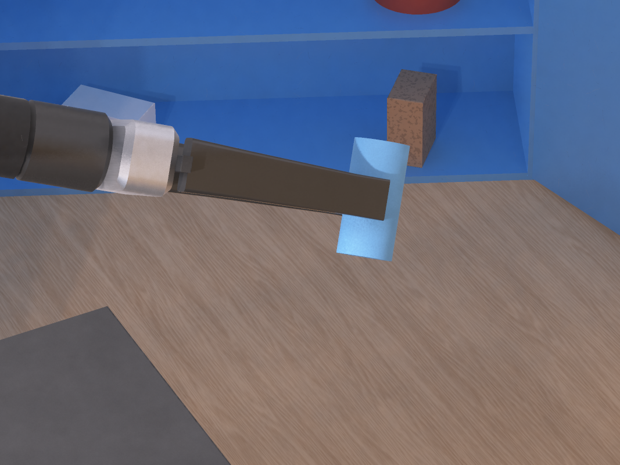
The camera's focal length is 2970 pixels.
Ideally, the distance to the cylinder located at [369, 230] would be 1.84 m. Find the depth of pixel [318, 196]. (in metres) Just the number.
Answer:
1.59
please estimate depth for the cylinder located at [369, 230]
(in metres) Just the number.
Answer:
1.61
